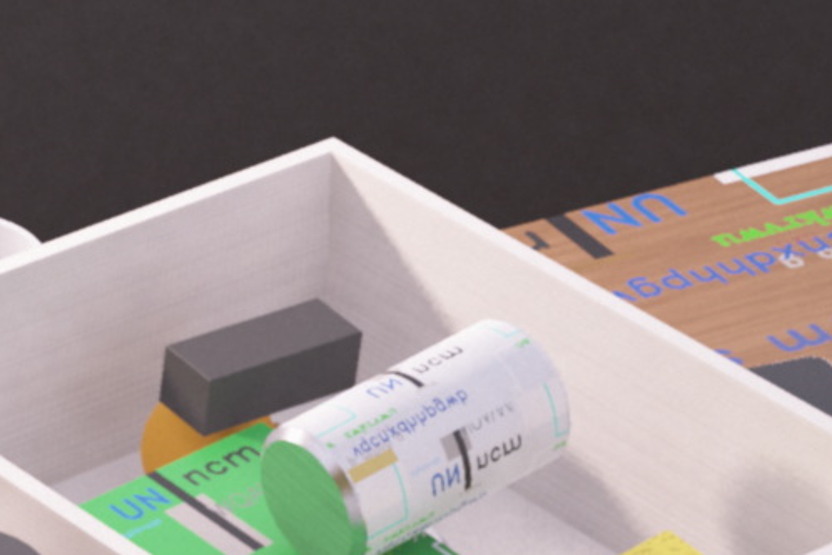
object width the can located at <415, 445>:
0.06 metres
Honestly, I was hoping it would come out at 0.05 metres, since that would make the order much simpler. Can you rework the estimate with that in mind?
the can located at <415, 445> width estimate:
0.06 metres
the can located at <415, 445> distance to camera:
2.32 metres
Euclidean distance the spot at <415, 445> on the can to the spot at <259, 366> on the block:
0.13 metres
